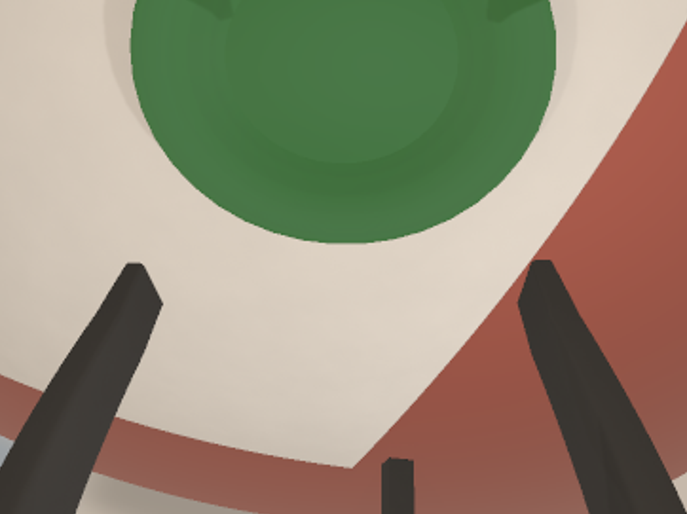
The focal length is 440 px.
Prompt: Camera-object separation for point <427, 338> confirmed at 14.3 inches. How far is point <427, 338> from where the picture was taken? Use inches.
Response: 14.3 inches

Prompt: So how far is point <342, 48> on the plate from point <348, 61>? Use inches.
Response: 0.3 inches

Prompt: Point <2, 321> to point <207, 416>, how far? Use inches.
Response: 10.8 inches

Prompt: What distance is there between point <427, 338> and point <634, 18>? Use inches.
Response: 11.2 inches

